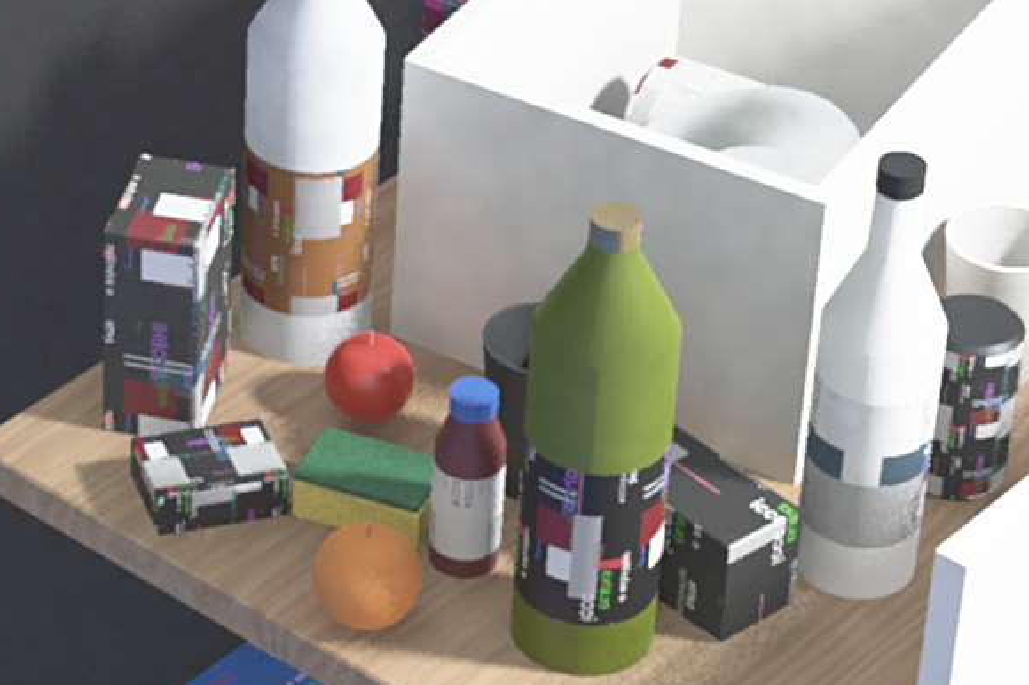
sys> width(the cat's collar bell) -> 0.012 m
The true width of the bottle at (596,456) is 0.09 m.
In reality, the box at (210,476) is 0.09 m wide.
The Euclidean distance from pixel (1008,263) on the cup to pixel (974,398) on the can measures 0.19 m.
